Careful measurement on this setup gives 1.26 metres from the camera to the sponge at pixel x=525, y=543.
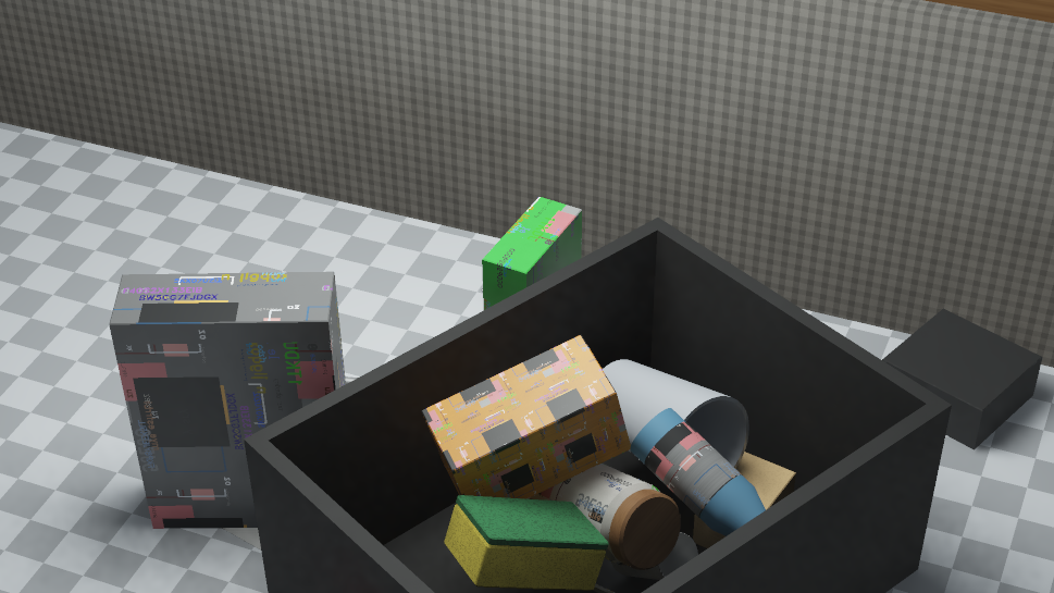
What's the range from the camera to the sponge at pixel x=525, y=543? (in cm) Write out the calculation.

Distance ≈ 126.0 cm (from the question)
There's nothing to calculate: the depth is 126.0 cm.
